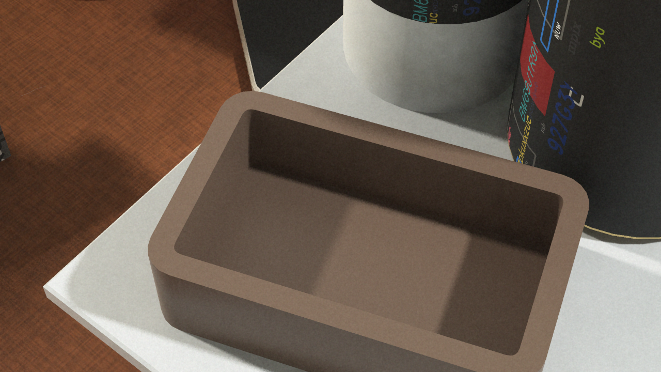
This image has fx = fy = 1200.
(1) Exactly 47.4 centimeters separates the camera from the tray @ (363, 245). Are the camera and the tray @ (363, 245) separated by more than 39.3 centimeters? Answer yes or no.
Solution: Yes.
